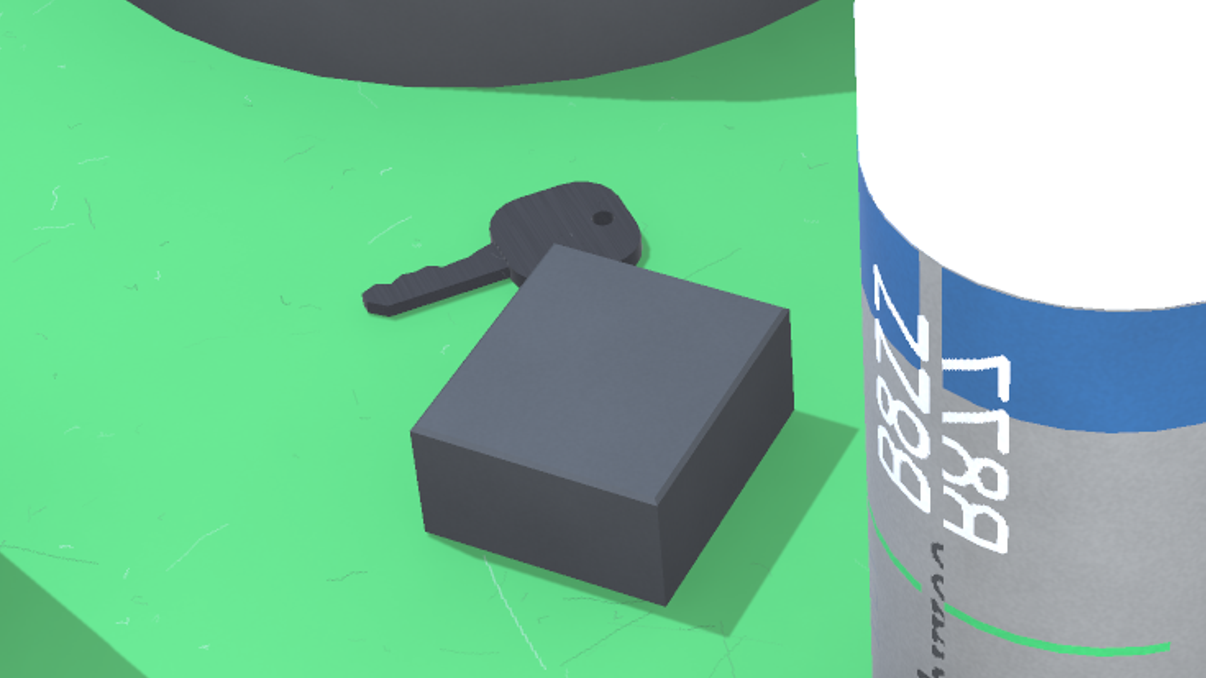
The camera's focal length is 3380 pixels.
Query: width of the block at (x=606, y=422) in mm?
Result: 51mm
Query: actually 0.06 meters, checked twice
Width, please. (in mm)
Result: 60mm
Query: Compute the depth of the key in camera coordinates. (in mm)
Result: 698mm
